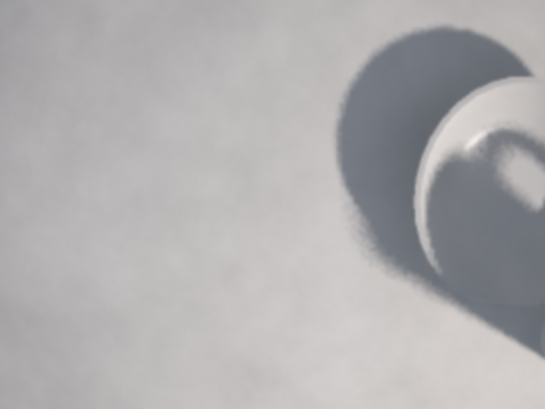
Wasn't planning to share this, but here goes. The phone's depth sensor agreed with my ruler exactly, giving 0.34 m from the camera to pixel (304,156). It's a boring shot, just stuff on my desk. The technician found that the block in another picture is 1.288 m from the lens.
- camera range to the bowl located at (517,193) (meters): 0.331
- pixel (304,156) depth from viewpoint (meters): 0.34
